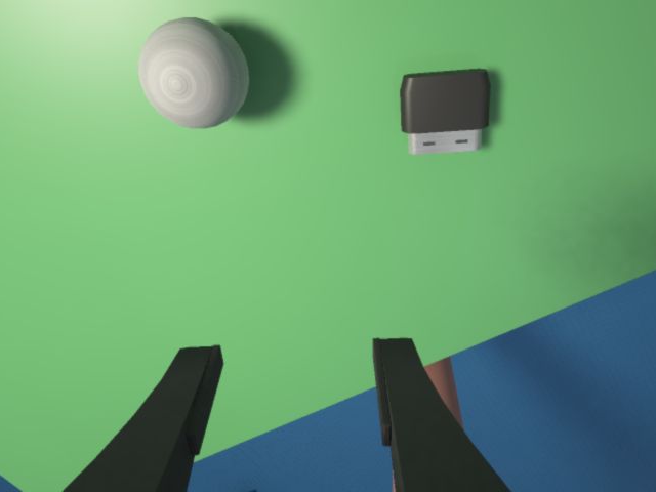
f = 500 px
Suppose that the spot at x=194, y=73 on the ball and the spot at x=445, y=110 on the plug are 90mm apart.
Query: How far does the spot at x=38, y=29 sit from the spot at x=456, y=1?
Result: 158mm
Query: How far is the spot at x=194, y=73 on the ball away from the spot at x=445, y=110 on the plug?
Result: 90mm
